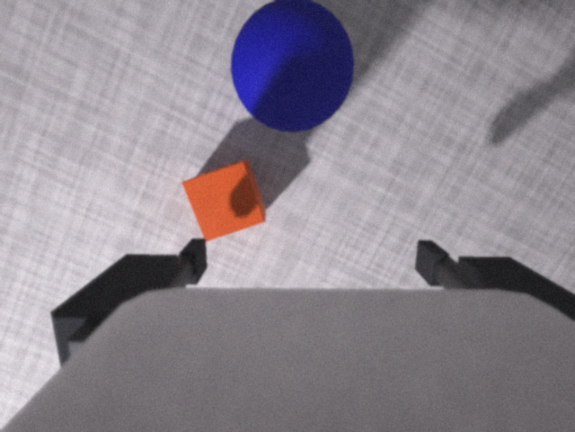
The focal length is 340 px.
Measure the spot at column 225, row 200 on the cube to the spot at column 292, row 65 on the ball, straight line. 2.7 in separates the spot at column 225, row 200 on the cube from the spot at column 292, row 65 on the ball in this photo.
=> 2.7 in.
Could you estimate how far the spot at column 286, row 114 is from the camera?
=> About 5.7 in.
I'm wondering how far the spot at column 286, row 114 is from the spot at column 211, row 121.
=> About 2.4 in.
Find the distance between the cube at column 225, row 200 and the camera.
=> About 6.5 in.
